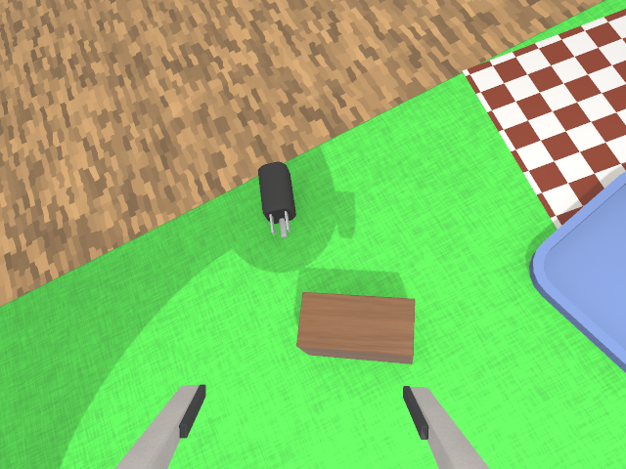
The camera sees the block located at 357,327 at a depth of 31.3 cm.
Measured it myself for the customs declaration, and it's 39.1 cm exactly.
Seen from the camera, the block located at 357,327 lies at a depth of 39.1 cm.
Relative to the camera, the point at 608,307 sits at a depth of 41.3 cm.
